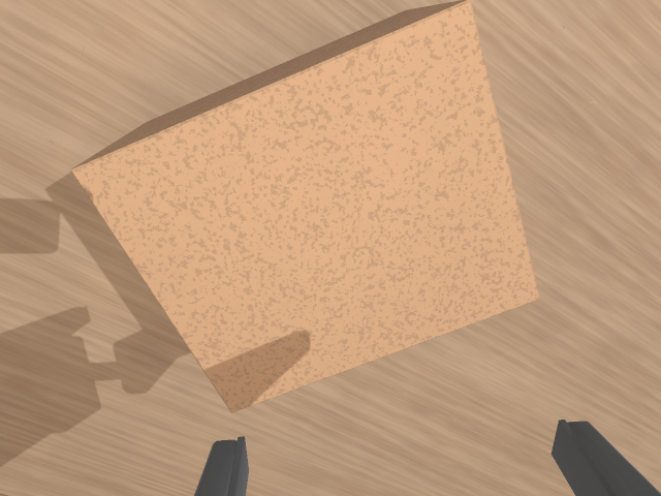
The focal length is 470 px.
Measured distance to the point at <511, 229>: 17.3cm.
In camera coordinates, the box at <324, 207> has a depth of 16.4cm.
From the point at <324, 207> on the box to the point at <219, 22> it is 11.6cm.
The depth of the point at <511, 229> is 17.3cm.
